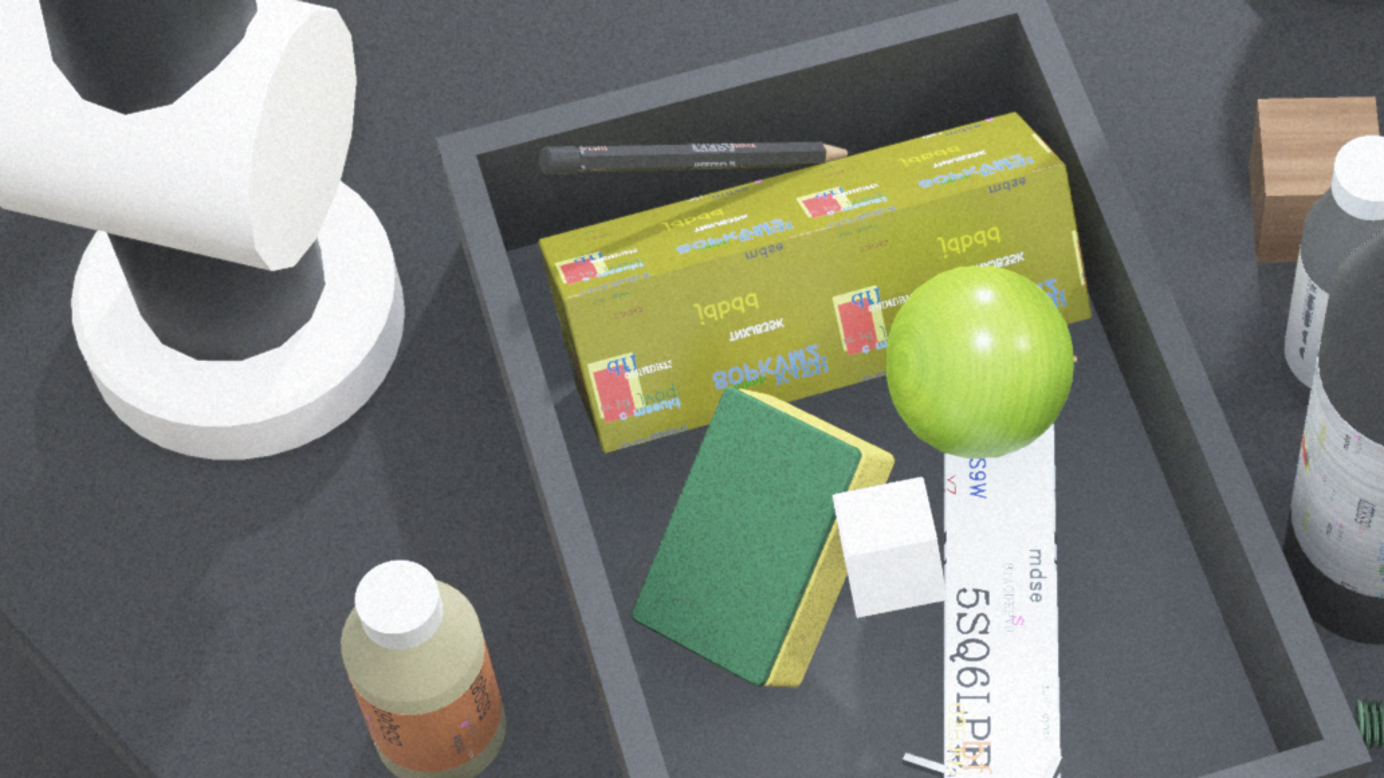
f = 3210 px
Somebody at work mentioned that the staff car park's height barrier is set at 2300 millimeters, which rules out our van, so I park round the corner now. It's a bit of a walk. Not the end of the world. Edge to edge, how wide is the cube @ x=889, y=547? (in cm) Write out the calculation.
Distance from the camera ~ 119.5 cm
Endpoints: (845, 556), (935, 538)
Apparent span = sqrt((935 - 845)**2 + (556 - 538)**2) = 92 px
Physical span = distance from the camera * apparent span / focal length = 119.5 * 92 / 3210 = 3.4 cm
